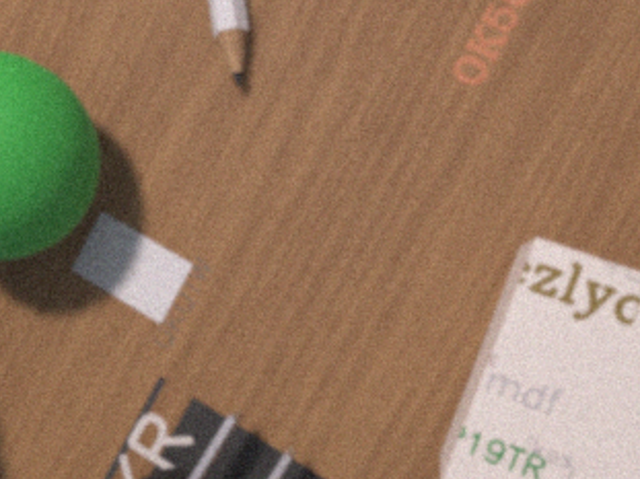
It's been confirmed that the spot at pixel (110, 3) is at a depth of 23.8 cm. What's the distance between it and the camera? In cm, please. 23.8
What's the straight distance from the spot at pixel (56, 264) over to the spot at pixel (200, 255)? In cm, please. 4.4
